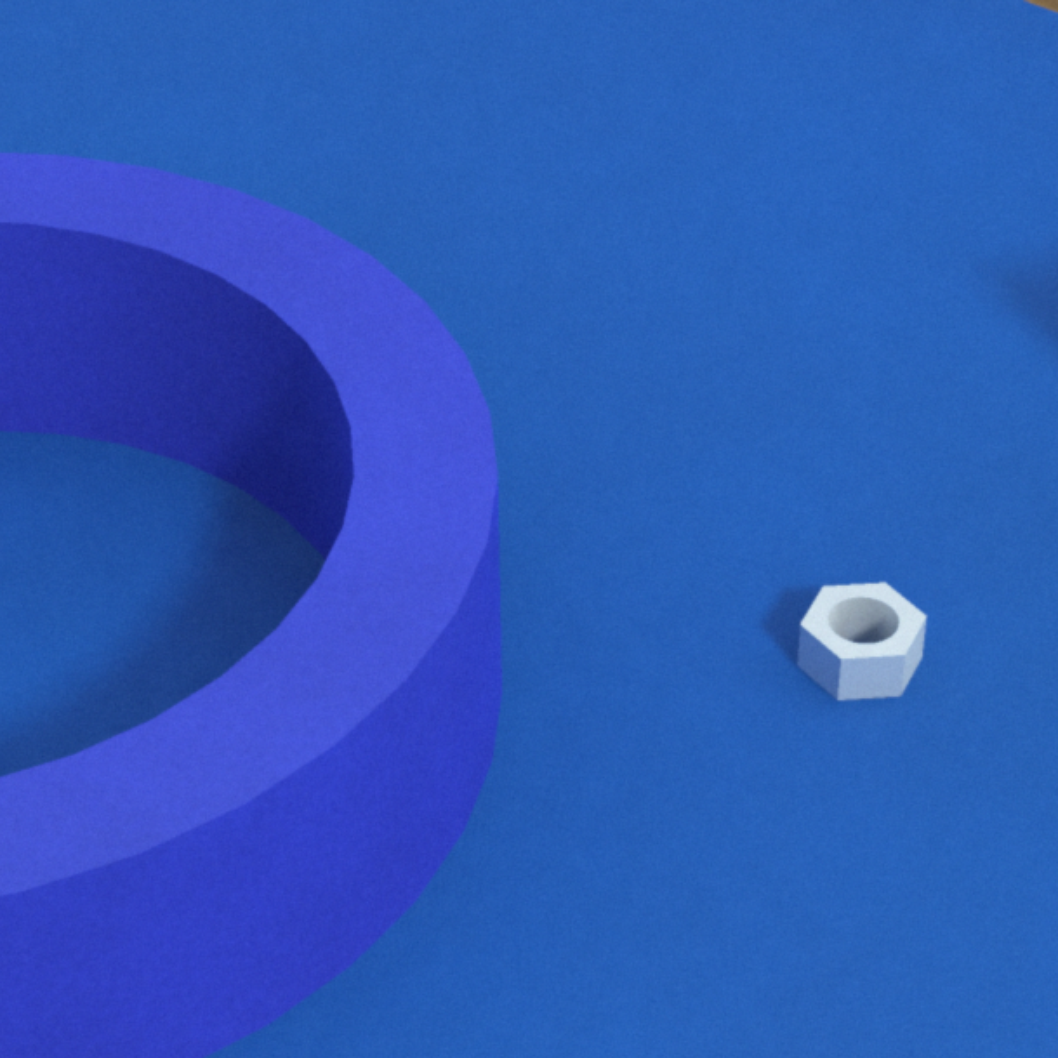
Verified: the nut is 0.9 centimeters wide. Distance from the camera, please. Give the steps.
Physical size = 0.9 cm (your figure)
Opposite edges: (800, 641), (923, 641)
Size in pixels = 923 - 800 = 123 px
Focal length ≈ 2910 px
Depth = focal length × physical size / size in pixels = 2910 × 0.9 / 123 = 21.3 cm
